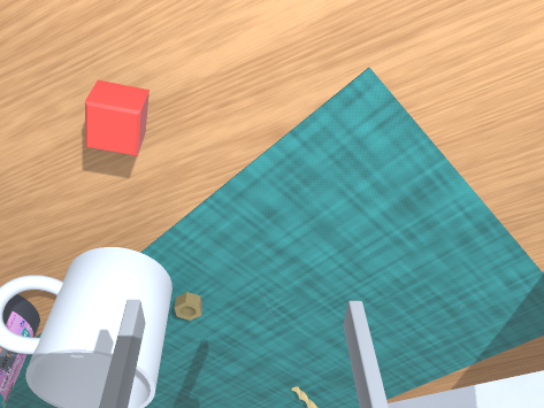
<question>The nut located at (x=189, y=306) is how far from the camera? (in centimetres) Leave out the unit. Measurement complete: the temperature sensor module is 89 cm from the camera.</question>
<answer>34.1</answer>
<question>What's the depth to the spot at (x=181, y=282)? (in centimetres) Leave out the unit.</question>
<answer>33.9</answer>
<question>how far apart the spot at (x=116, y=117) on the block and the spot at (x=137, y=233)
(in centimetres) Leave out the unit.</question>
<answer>10.8</answer>
